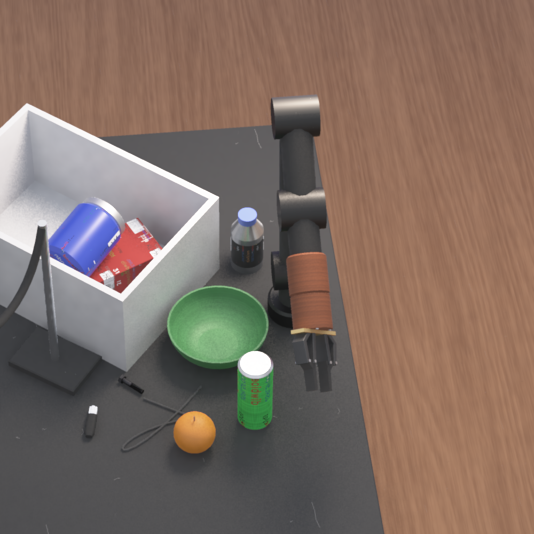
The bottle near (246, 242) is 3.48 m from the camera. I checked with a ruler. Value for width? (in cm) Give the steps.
Distance = 348.0 cm, as given
Endpoints: (230, 240), (263, 240)
Apparent size = 263 - 230 = 33 px
Focal length ≈ 2160 px
True size = distance · apparent size / focal length = 348.0 · 33 / 2160 = 5.3 cm
